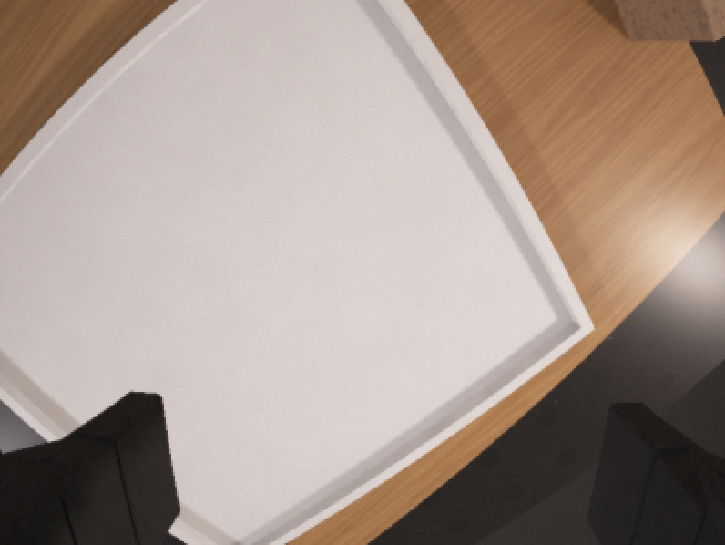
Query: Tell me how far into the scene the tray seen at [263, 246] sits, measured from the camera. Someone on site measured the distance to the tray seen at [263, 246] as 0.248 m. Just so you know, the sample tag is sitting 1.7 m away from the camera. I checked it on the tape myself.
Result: 0.248 m.
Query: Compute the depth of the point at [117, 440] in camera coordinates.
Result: 0.068 m.
